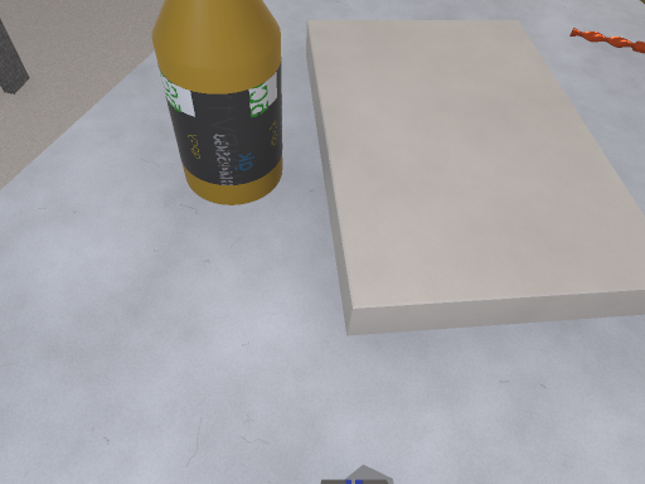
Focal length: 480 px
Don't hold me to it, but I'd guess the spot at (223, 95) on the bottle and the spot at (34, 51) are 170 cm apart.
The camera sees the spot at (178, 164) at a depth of 27 cm.
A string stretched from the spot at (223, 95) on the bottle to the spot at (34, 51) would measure 207 cm.
